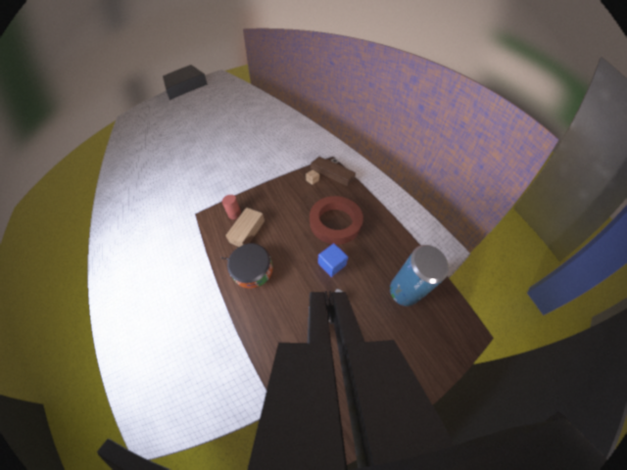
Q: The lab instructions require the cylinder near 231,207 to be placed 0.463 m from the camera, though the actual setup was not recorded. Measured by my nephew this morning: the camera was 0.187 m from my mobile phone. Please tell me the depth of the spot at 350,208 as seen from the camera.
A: The spot at 350,208 sits about 0.501 m away.
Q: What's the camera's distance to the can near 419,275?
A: Depth: 0.306 m.
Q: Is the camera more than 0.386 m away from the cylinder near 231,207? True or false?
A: True
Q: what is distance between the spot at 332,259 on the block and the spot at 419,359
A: It's about 0.247 m.
